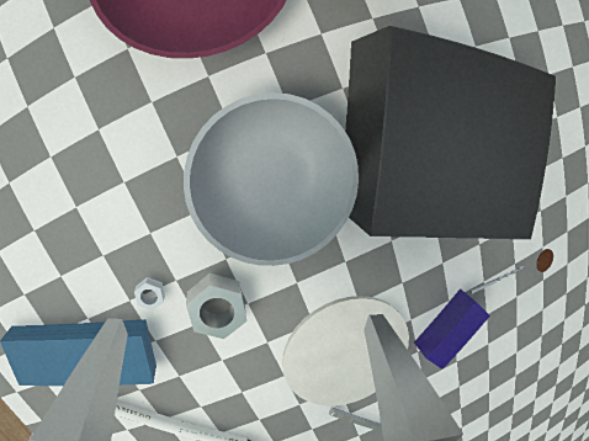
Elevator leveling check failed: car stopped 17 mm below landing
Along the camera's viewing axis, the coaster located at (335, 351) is 252 mm out.
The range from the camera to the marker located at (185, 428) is 243 mm.
